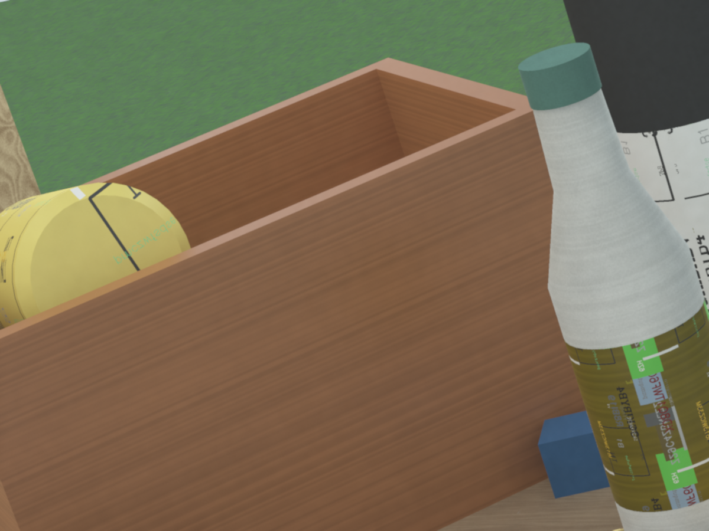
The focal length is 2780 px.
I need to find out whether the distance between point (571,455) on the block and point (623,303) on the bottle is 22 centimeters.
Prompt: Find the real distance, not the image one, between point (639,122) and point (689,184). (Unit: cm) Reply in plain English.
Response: Straight line: 3.6 centimeters.

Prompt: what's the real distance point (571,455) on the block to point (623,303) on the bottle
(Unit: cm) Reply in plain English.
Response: The distance is about 18.5 centimeters.

